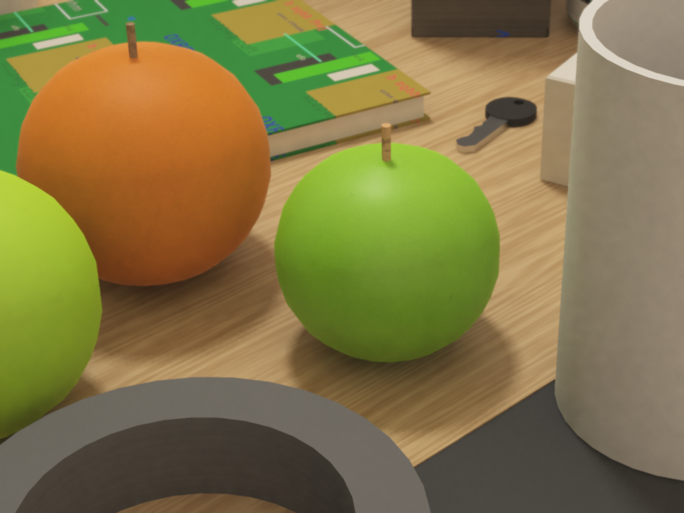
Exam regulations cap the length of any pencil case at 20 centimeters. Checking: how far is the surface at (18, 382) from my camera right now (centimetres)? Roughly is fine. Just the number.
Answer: 35
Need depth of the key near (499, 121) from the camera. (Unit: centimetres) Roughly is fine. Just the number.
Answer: 52
